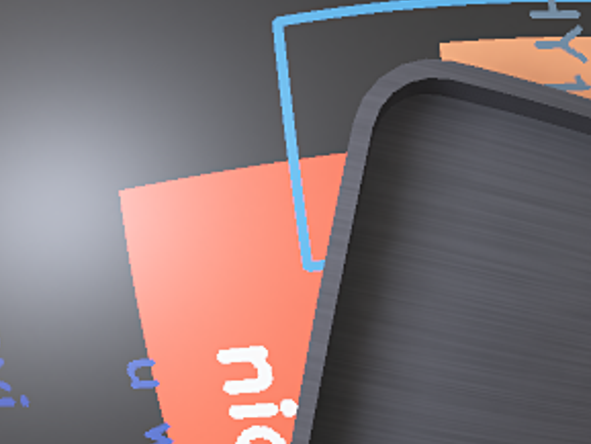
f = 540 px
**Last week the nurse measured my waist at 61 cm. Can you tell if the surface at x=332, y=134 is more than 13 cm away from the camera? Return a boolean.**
True

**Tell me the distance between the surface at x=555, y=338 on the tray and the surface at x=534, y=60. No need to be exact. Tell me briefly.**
Estimated: 10 cm.

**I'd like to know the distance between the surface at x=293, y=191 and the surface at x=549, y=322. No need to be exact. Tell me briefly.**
The distance is about 10 cm.

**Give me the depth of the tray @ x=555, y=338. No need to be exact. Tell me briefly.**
Estimated at 17 cm.

